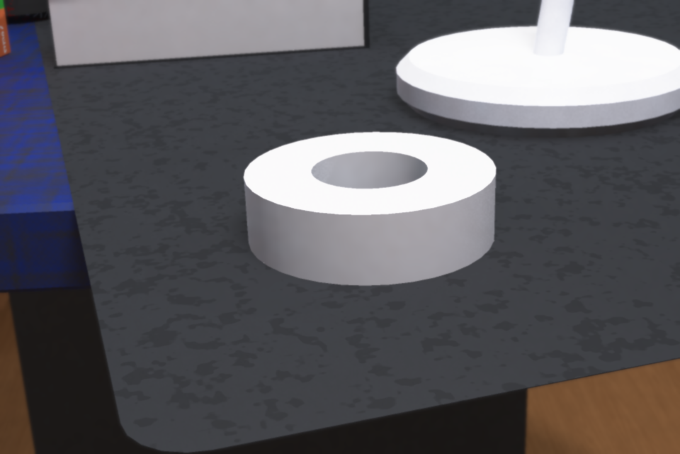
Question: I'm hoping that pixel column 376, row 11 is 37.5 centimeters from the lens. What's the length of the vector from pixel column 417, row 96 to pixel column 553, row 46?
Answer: 5.9 centimeters.

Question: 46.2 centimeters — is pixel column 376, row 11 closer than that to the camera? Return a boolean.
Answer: False

